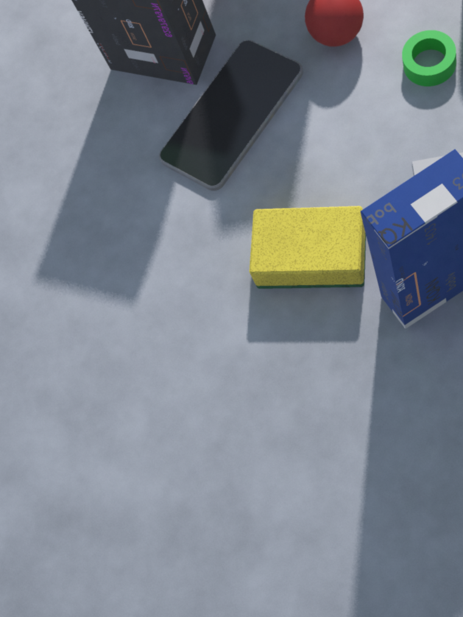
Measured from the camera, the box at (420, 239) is 82.6 centimeters away.
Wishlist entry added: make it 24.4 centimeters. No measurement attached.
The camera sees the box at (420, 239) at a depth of 82.6 centimeters.
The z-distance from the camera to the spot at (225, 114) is 107.5 centimeters.
